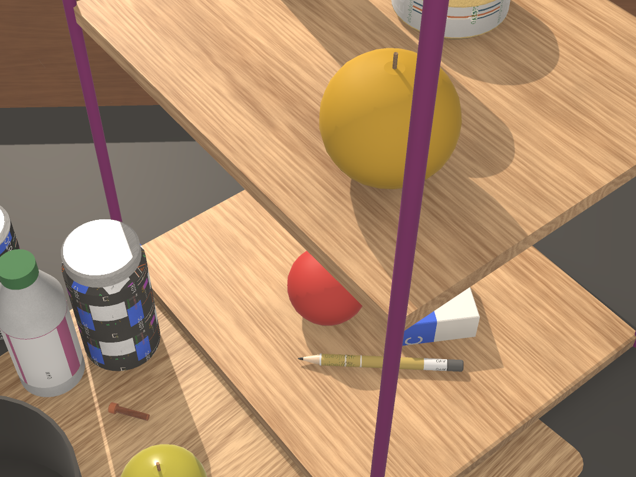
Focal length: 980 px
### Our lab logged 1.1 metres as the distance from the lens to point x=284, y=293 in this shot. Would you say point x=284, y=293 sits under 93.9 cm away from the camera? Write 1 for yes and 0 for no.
0

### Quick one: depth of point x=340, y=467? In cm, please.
96.2 cm

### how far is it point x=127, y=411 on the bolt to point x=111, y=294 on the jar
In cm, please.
14 cm

